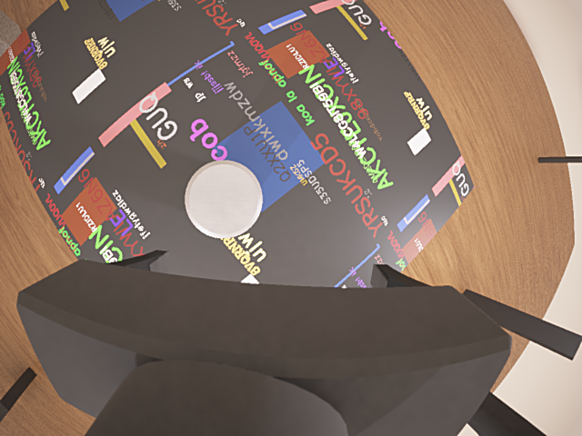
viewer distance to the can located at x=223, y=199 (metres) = 0.205
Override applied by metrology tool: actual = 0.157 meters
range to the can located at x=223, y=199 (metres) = 0.157
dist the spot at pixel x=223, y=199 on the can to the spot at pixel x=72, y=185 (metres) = 0.197
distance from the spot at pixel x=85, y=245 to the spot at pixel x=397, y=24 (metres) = 1.573
